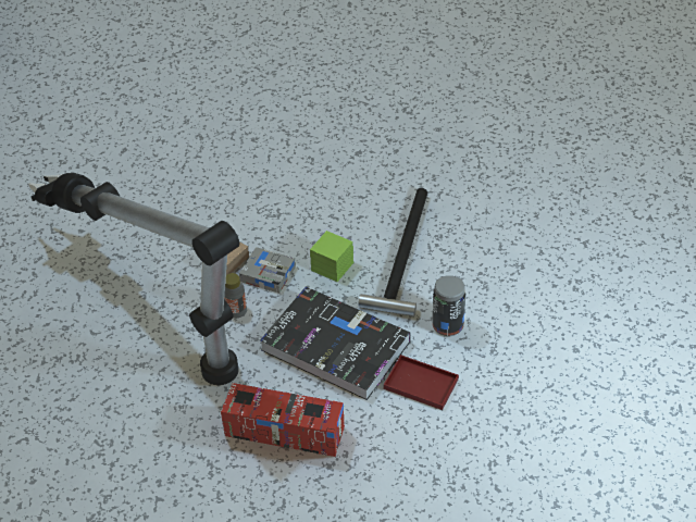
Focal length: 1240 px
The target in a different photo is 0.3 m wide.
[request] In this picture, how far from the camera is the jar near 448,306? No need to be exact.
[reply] About 2.3 m
